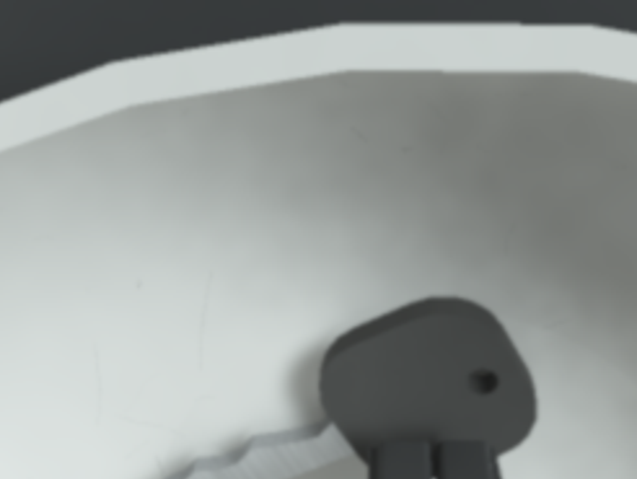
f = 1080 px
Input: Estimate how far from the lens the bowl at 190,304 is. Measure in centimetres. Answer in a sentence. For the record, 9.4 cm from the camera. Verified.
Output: The answer is 9.4 cm.
